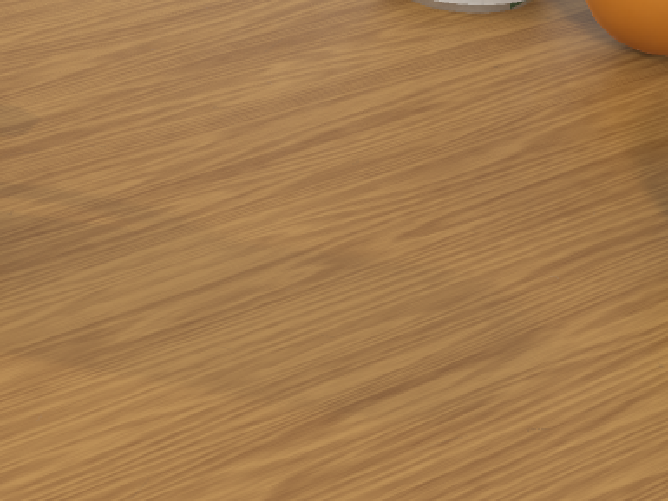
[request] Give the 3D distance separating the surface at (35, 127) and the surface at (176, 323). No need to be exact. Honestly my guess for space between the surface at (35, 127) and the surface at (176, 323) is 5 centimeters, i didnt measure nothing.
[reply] approx 15 centimeters
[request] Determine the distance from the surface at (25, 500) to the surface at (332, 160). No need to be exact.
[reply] About 23 centimeters apart.
